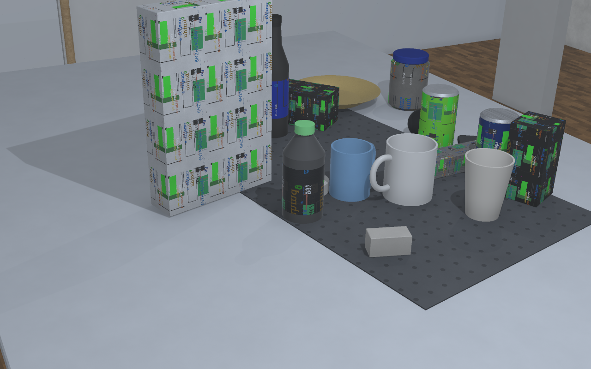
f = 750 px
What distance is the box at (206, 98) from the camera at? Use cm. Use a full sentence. The camera is separated from the box at (206, 98) by 112.9 cm.
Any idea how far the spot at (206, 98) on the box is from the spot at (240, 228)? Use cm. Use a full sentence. Going straight from the spot at (206, 98) on the box to the spot at (240, 228) covers 20.2 cm.
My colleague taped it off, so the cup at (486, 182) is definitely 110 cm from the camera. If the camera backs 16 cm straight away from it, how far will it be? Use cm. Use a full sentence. Going by the figure you gave, it's 126 cm.
